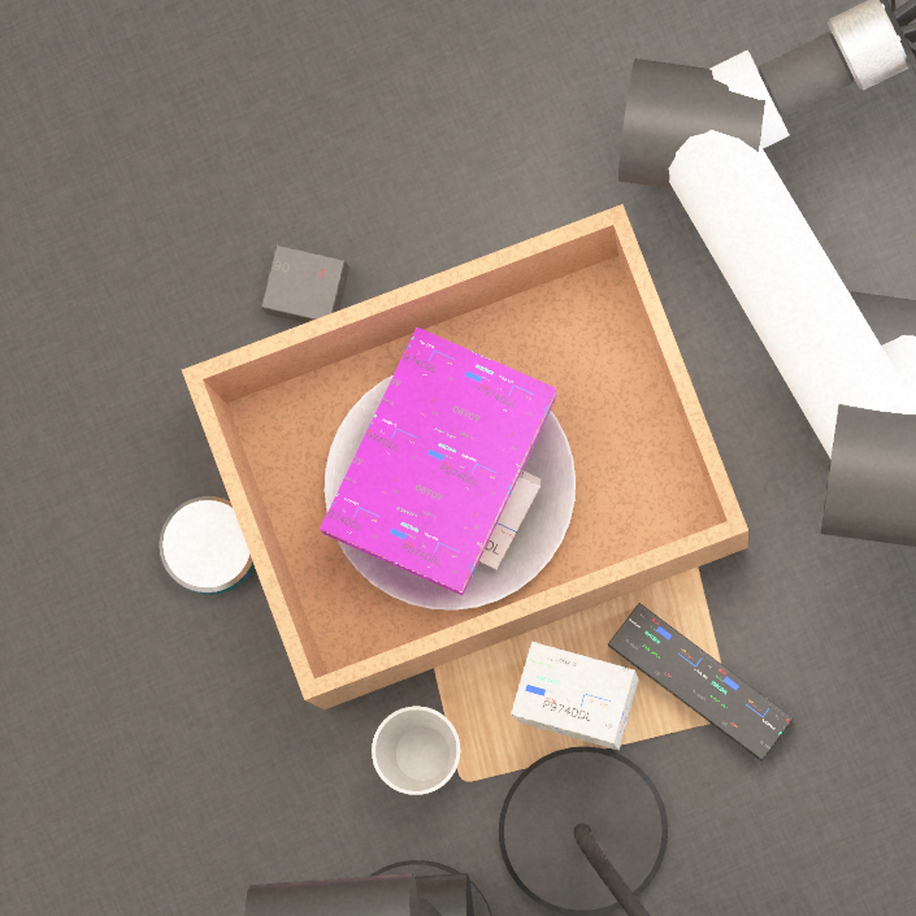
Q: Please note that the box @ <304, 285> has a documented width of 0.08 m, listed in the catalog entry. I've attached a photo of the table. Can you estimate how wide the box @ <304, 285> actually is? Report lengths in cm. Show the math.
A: True size = 8.0 cm, as given
Answer: 8.0 cm
